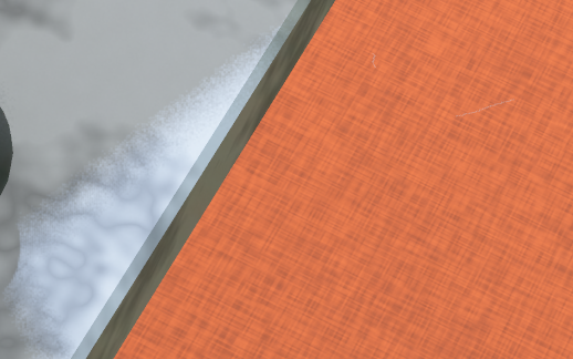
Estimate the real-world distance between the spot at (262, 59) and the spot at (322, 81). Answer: 0.857 meters
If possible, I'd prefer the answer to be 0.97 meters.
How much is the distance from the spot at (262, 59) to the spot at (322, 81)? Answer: 0.857 meters
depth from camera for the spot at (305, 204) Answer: 1.351 meters
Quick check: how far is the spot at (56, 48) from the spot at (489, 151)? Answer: 0.873 meters
